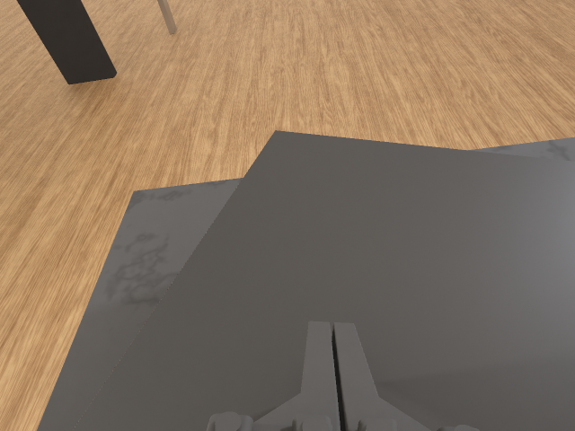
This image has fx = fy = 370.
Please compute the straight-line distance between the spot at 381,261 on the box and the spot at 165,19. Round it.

My estimate is 277 centimetres.

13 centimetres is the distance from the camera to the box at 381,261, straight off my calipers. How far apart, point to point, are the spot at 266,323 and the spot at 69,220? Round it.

142 centimetres

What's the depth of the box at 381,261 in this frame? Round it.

13 centimetres, going by the figure you gave.

